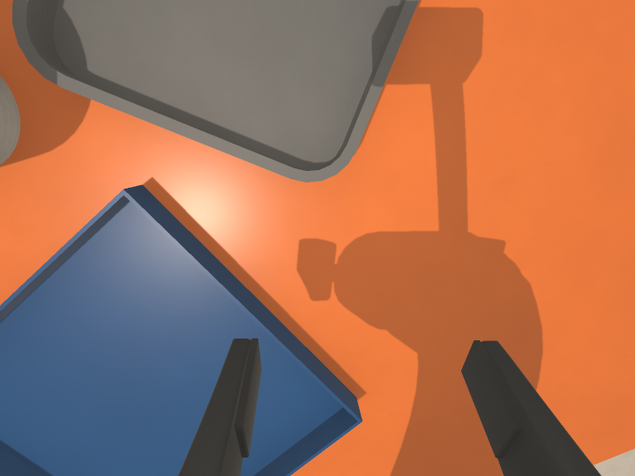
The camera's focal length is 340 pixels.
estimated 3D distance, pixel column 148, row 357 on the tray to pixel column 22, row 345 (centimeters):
6.9
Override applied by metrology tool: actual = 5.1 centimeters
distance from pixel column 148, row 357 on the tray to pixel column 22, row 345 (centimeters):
5.1
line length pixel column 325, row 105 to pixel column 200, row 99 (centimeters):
4.6
